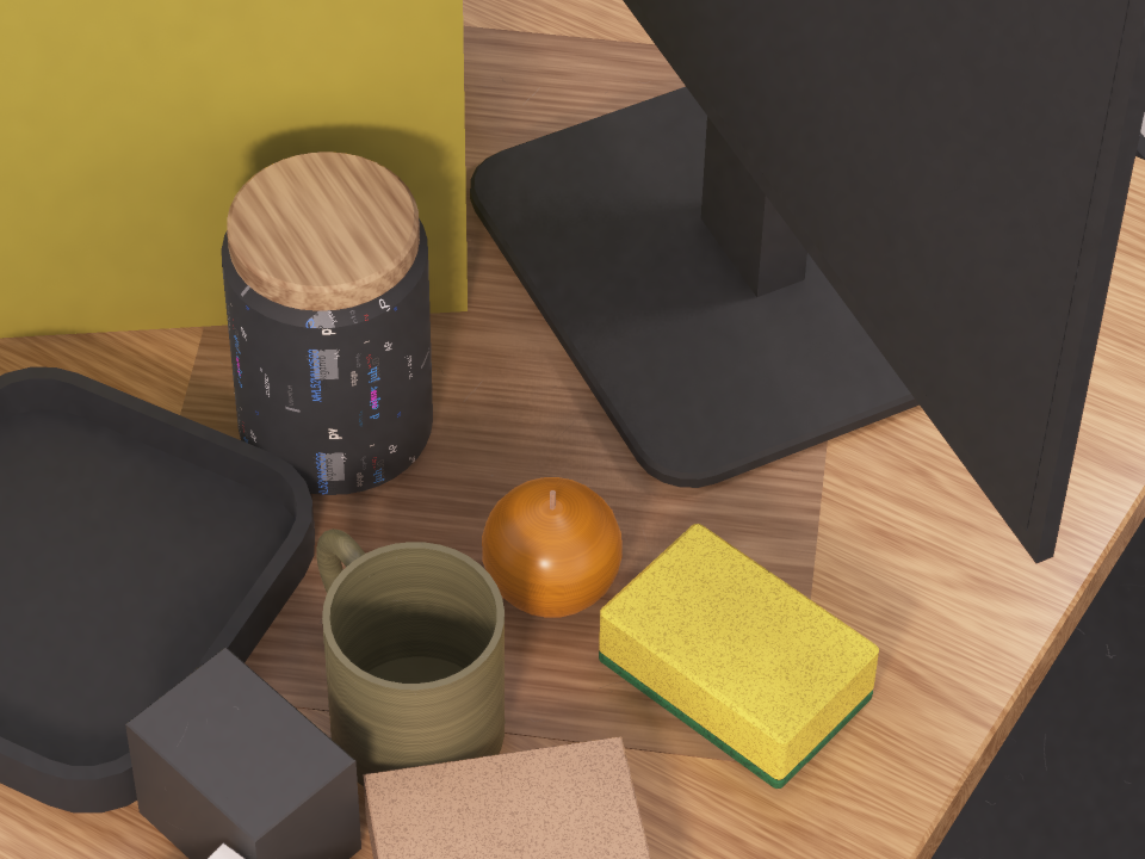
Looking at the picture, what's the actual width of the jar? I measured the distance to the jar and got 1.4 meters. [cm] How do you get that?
Depth ~ 140.0 cm (as stated)
Opposite edges: (228, 327), (429, 319)
Apparent size = sqrt((429 - 228)**2 + (327 - 319)**2) = 201 px
Focal length ~ 3300 px
Real size = depth * apparent size / focal length = 140.0 * 201 / 3300 = 8.5 cm
